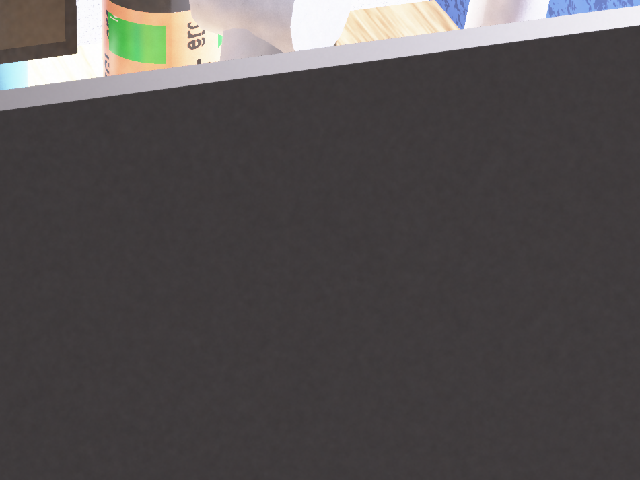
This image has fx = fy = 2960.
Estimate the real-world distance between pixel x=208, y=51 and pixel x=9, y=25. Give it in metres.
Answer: 0.14 meters
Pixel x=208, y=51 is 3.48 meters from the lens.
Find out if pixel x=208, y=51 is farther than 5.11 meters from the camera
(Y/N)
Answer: N
